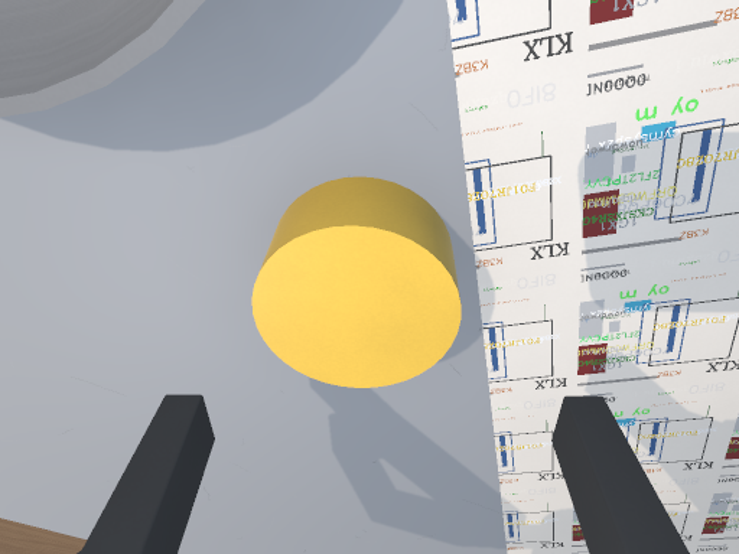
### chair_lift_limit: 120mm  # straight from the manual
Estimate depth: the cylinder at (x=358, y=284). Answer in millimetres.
~120mm

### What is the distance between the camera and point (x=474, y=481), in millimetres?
~206mm

